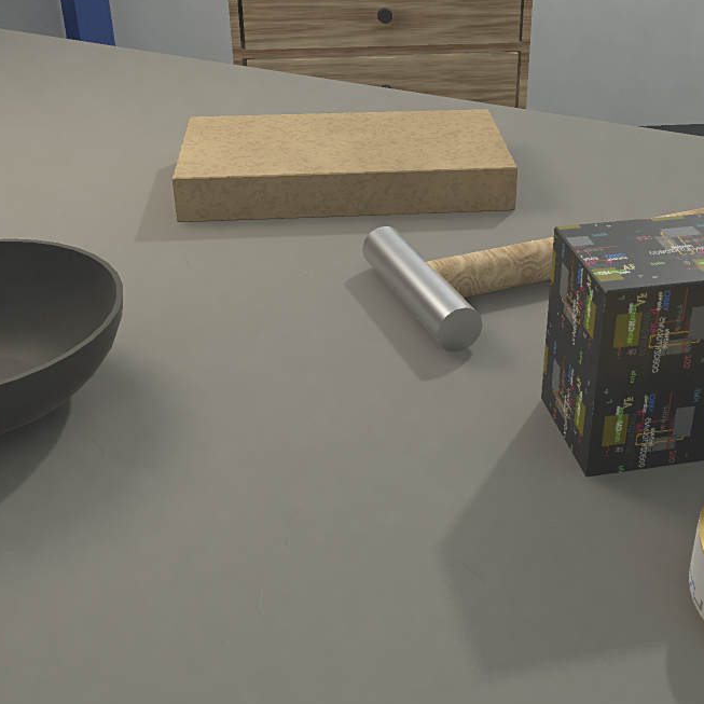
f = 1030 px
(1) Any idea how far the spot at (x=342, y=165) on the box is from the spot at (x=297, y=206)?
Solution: 4.2 cm
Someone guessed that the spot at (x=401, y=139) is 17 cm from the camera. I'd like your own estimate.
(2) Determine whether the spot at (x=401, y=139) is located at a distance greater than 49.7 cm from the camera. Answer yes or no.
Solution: Yes
